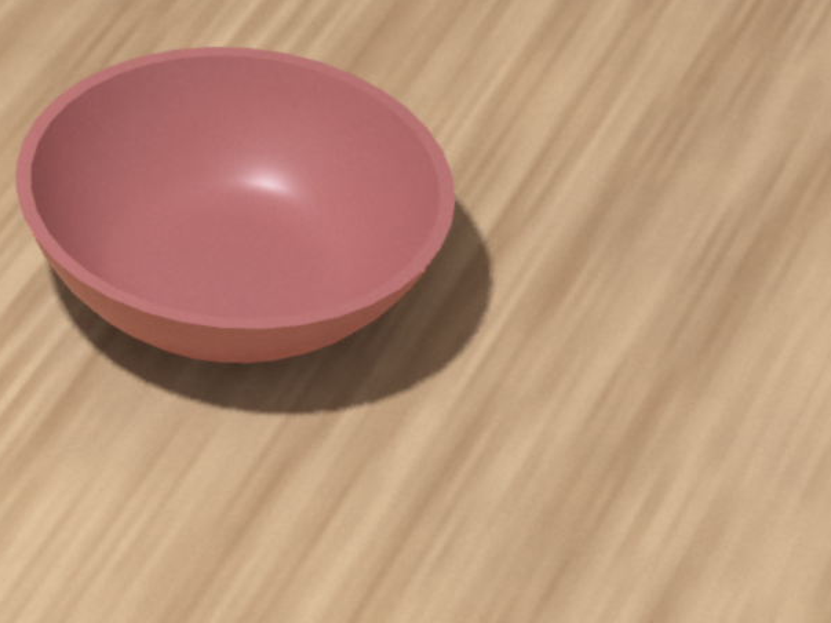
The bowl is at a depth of 84.6cm.
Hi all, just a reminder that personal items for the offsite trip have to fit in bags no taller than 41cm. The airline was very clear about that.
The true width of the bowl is 8.6cm.
